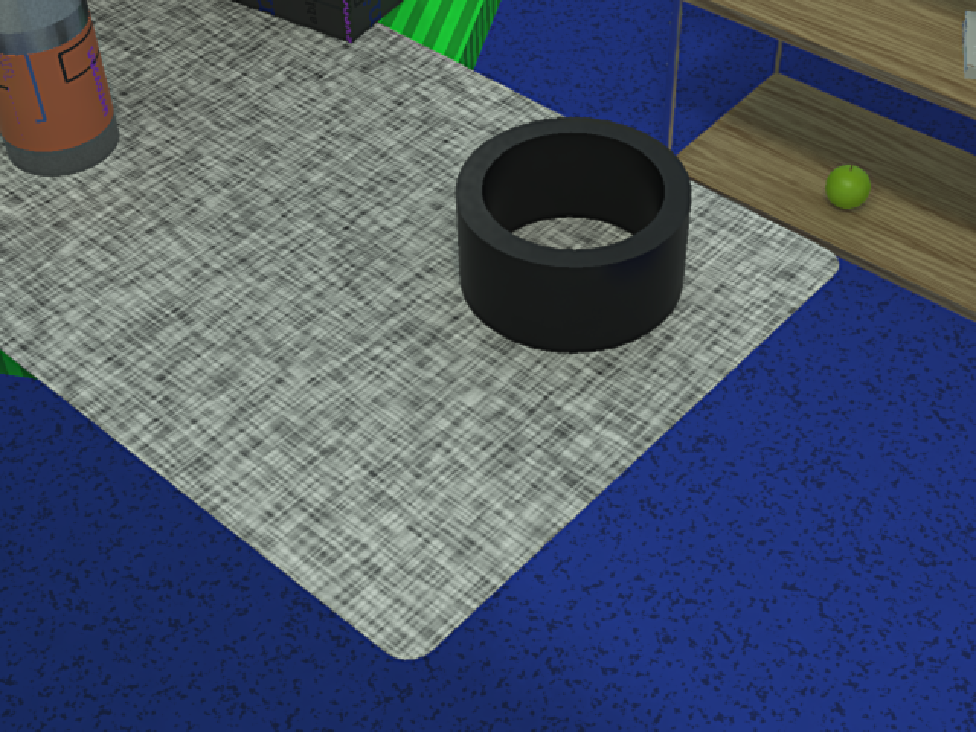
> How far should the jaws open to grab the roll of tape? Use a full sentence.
In reality, the roll of tape is 9.3 cm wide.
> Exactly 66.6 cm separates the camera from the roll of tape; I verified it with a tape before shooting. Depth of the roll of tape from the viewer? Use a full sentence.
In camera coordinates, the roll of tape has a depth of 66.6 cm.
